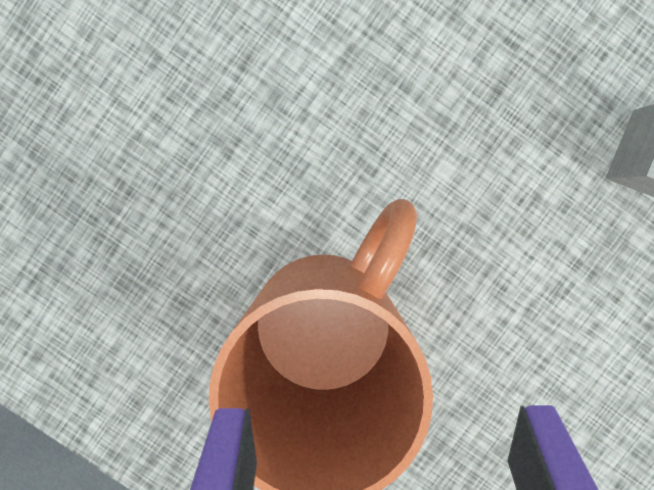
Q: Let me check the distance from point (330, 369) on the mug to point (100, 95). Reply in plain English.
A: My estimate is 18.1 centimetres.
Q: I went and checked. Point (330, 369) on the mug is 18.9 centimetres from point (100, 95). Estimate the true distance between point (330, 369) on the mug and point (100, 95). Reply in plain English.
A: It comes to 18.9 centimetres.
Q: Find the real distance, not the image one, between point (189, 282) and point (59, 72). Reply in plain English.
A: Straight line: 12.8 centimetres.
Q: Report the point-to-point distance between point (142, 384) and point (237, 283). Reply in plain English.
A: I get 7.7 centimetres.
